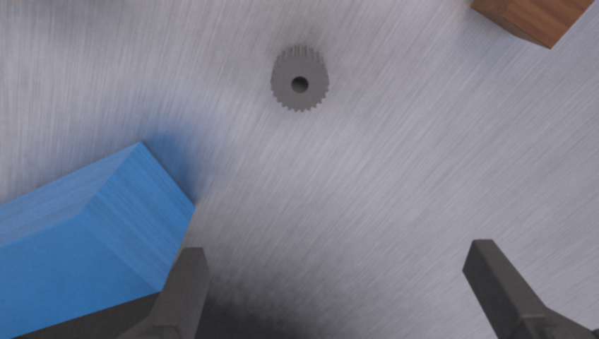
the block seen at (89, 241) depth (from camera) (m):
0.16
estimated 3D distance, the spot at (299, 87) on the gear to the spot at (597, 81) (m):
0.17
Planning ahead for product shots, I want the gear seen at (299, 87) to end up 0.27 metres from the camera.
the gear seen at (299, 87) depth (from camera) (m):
0.17
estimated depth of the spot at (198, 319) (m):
0.11
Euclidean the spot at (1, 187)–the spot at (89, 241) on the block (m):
0.14
